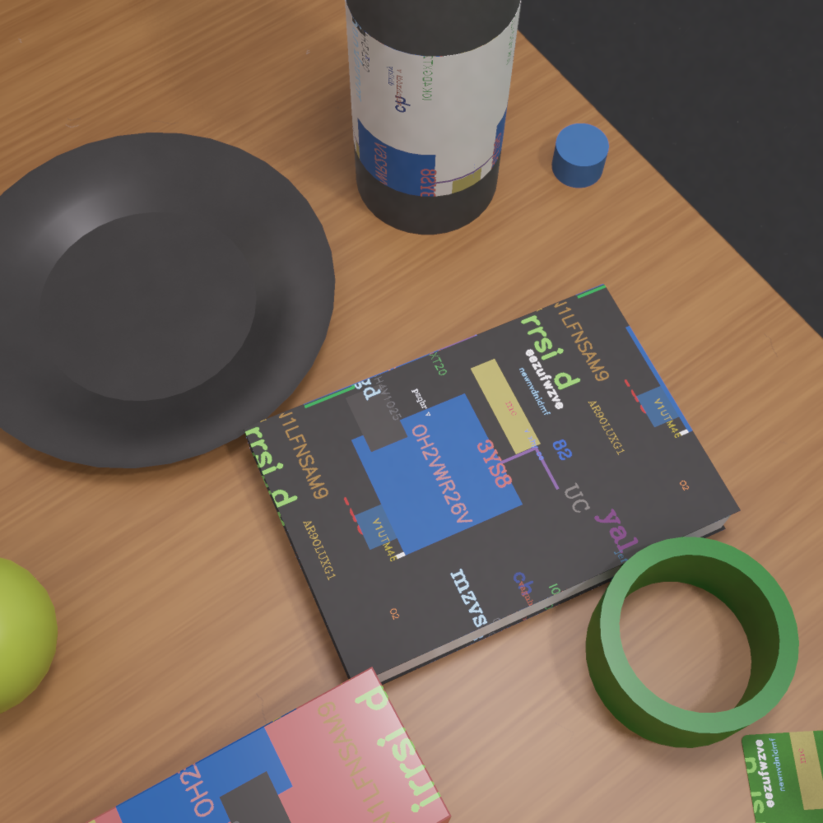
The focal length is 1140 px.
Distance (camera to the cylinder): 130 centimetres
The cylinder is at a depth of 130 centimetres.
